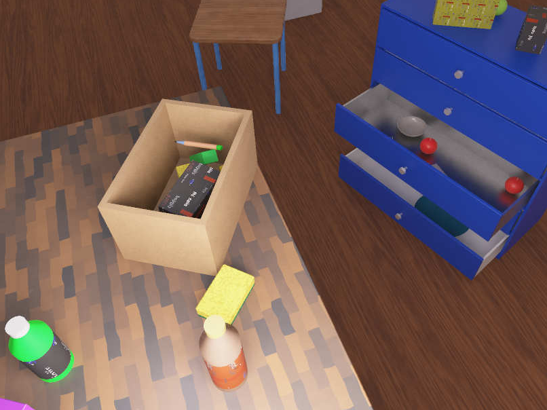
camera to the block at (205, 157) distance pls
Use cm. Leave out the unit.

101.8

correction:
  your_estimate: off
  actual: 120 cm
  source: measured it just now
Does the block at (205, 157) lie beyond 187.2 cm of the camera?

No

